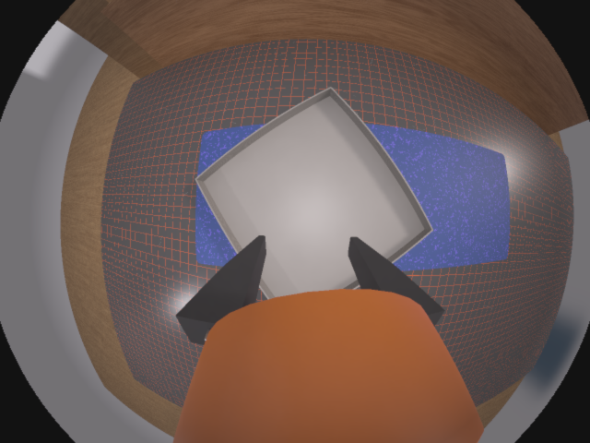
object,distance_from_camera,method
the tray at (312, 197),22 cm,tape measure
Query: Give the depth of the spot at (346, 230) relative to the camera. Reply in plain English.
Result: It's 21.6 cm away.
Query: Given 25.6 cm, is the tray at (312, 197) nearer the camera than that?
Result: yes
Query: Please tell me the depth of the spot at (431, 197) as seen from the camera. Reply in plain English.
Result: Depth: 20.6 cm.
